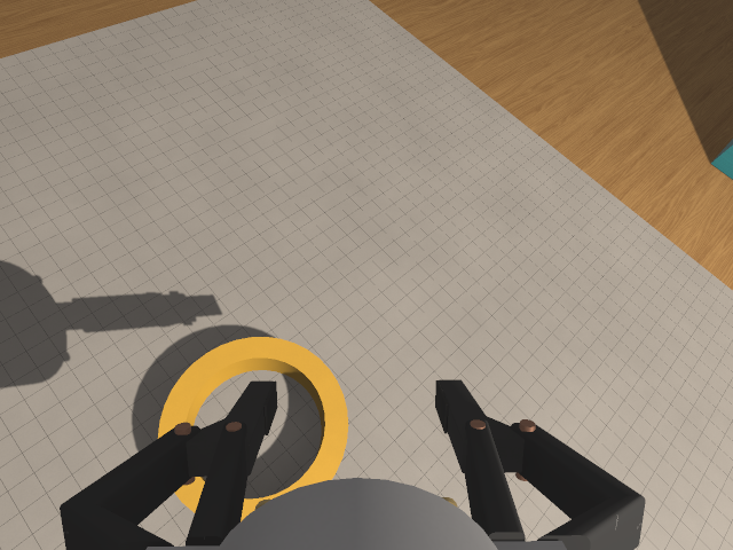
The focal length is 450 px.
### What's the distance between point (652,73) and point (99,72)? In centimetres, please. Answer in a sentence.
It comes to 242.6 cm.

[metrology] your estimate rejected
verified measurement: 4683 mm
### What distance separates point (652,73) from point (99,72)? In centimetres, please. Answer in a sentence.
It comes to 468.3 cm.

